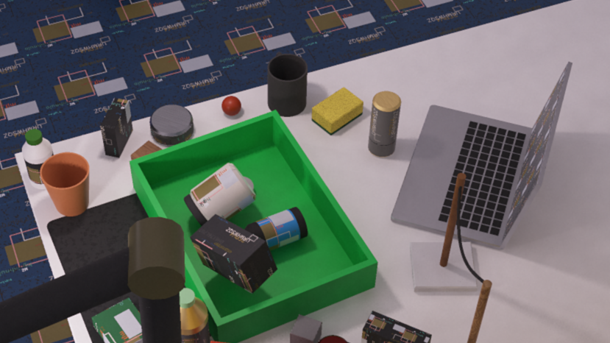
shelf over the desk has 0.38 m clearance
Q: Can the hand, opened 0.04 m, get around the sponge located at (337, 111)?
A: No.
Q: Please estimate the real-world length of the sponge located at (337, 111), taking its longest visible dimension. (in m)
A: Approximately 0.1 m.
